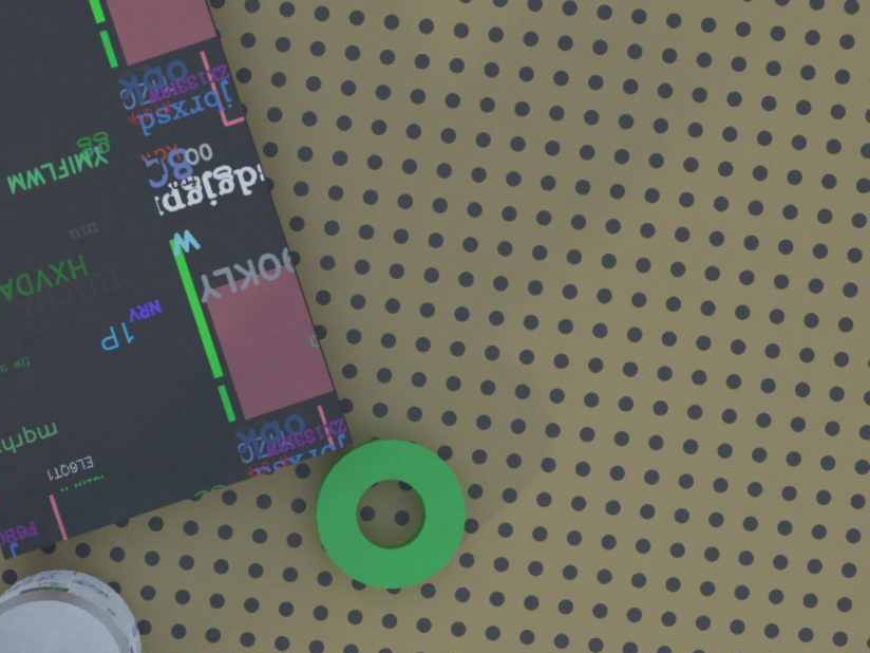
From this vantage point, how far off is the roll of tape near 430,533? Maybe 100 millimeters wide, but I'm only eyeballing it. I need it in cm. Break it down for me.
Real span ~ 6.9 cm
Opposite edges: (337, 460), (443, 566)
Apparent span = sqrt((443 - 337)**2 + (566 - 460)**2) = 150 px
Focal length ~ 2510 px
Distance = focal length * real span / apparent span = 2510 * 6.9 / 150 = 115.5 cm
